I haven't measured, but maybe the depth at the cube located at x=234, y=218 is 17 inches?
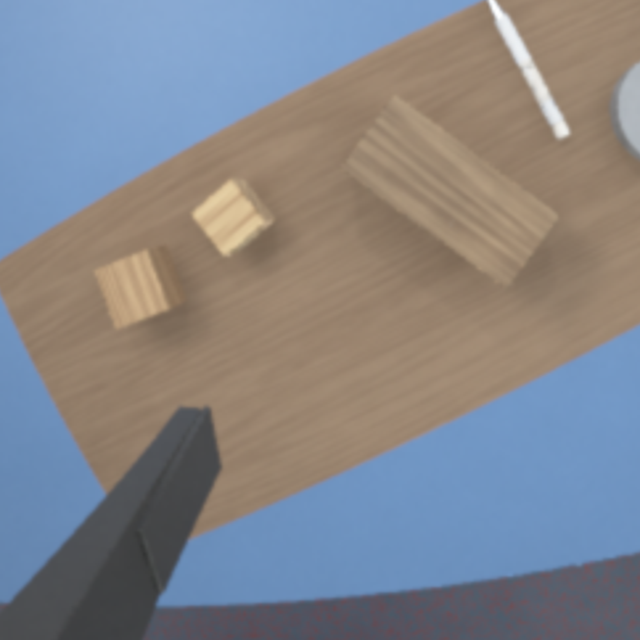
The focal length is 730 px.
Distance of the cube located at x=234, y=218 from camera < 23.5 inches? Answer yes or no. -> yes
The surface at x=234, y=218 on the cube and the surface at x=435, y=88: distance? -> roughly 5.5 inches
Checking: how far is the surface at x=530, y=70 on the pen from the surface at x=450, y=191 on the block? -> It's about 4 inches.
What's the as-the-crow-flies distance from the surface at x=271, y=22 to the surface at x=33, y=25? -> I'd say 6.6 inches.
